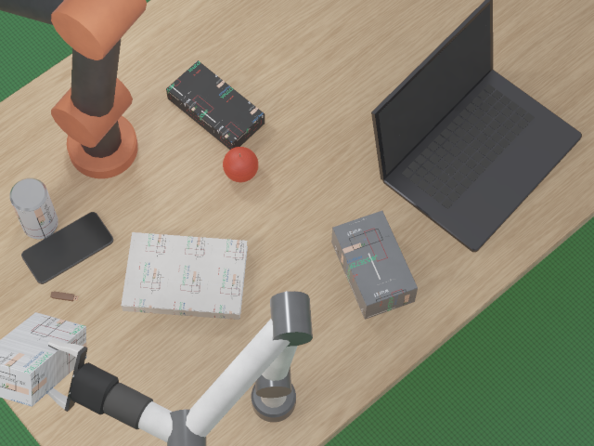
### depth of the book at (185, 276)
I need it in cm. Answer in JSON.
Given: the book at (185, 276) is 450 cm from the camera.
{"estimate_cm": 450}

